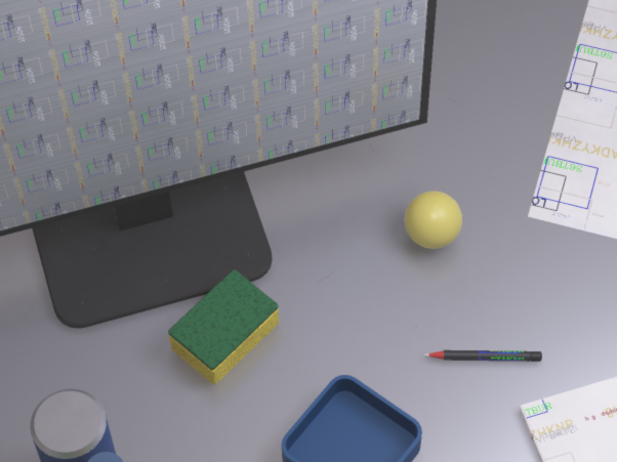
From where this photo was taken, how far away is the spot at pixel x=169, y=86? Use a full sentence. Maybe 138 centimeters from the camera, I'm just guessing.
The spot at pixel x=169, y=86 is at a depth of 157 centimeters.

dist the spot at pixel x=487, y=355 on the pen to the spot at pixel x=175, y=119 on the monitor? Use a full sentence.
A string stretched from the spot at pixel x=487, y=355 on the pen to the spot at pixel x=175, y=119 on the monitor would measure 37 centimeters.

